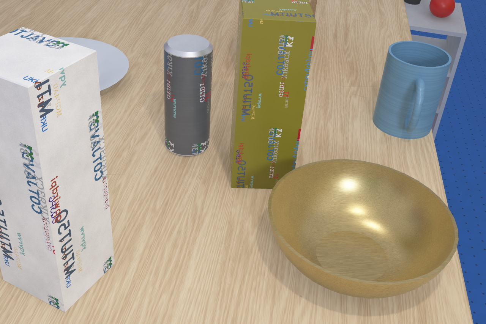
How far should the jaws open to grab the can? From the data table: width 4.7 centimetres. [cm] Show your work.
Real size ≈ 4.7 cm (from the question)
No estimate is needed, so the answer is 4.7 cm.
